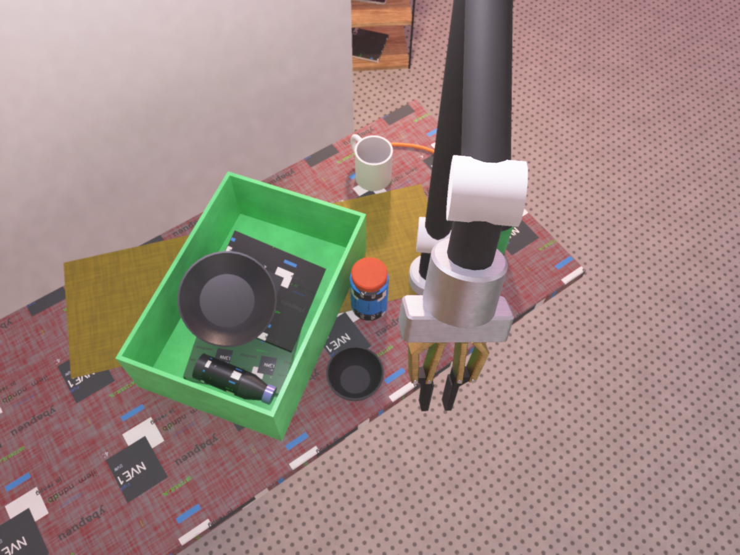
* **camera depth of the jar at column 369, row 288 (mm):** 1098
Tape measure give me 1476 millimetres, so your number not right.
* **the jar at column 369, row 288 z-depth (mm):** 1476
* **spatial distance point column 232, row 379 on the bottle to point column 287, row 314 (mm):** 185
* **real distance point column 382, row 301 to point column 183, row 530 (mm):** 630
